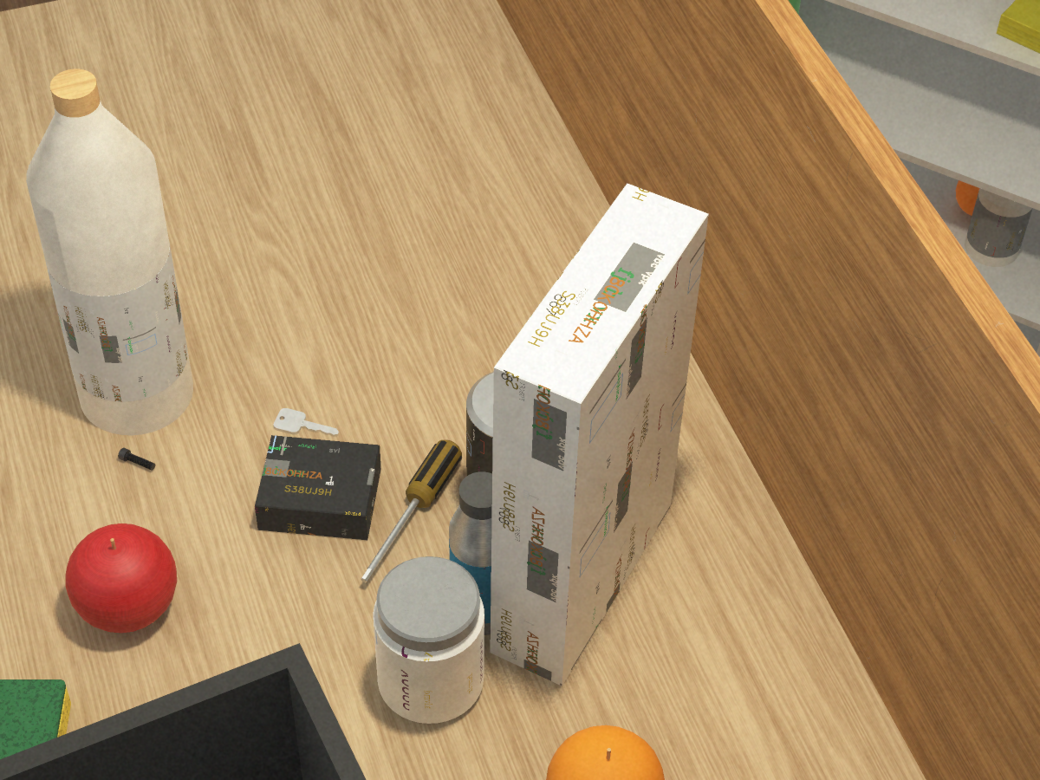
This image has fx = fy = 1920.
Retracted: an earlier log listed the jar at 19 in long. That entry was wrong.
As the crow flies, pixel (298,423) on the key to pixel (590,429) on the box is 16 in.
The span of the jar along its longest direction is 5 in.
